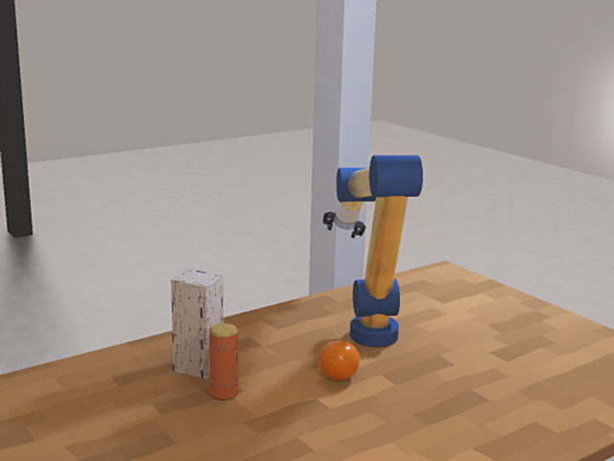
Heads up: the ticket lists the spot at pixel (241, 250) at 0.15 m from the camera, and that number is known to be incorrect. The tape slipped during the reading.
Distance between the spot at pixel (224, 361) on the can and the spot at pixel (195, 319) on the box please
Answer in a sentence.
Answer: That's roughly 0.12 m.
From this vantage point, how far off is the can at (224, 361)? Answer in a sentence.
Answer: The can at (224, 361) sits about 1.56 m away.
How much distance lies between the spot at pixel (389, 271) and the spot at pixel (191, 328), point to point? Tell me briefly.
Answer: Close to 0.41 m.
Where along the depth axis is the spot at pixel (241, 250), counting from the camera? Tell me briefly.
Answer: Maybe 4.38 m.
